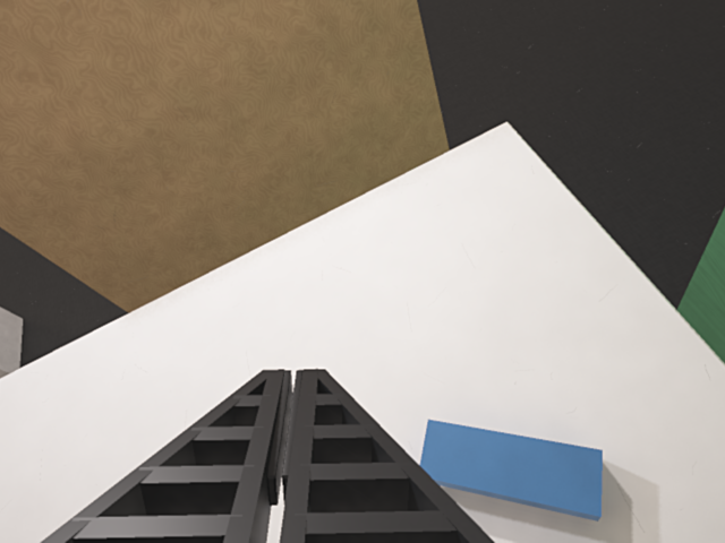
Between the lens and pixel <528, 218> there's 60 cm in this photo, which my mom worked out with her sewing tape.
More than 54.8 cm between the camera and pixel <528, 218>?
Yes
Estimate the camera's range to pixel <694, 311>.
Approx. 146.6 cm
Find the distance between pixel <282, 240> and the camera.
Approx. 69.5 cm
